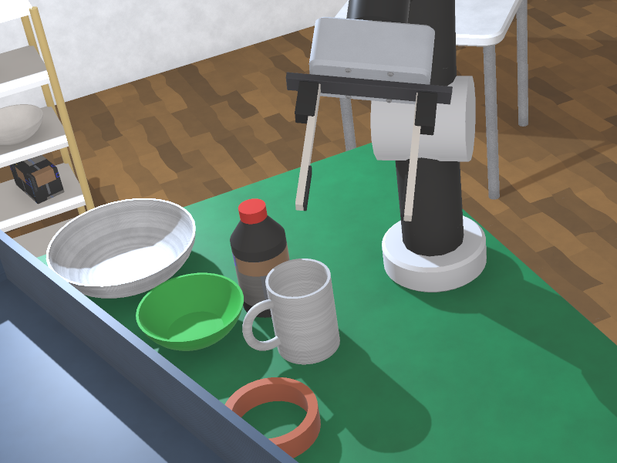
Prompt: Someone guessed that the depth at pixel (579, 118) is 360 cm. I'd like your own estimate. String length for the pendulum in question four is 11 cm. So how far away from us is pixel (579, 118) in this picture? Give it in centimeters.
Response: Approximately 305 cm.

